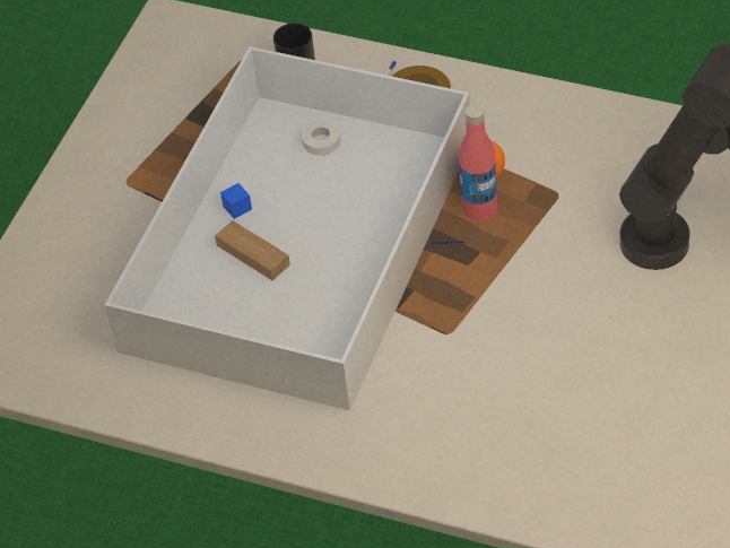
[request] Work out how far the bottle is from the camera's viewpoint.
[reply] 3.55 metres.
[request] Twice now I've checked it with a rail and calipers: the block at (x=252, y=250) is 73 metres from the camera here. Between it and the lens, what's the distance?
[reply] 73 metres can't be right. It looks like about 3.59 metres.
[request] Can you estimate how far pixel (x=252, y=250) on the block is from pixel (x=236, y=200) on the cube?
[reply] 0.11 metres.
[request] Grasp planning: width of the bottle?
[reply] 0.06 metres.
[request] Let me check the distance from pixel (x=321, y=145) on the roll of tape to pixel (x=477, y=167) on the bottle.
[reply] 0.33 metres.
